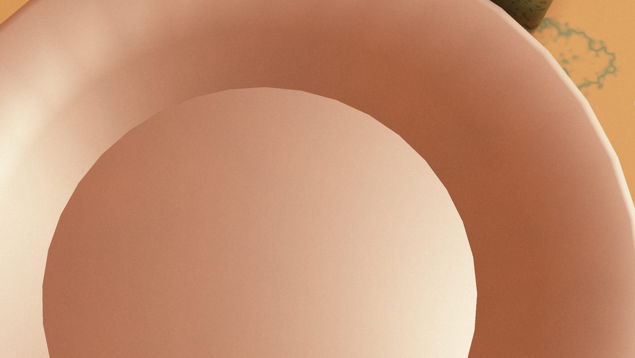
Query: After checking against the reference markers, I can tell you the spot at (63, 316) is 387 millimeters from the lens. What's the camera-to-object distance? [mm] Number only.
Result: 387
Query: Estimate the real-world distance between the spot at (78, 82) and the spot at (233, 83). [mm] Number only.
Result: 42
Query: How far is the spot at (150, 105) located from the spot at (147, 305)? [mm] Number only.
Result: 56
